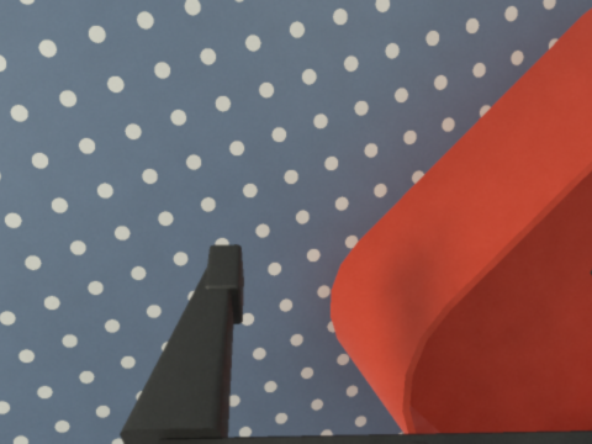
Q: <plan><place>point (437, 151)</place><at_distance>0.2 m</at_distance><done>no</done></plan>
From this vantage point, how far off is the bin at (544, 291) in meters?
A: 0.216
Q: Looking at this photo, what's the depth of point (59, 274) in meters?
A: 0.163
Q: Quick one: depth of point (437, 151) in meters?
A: 0.19
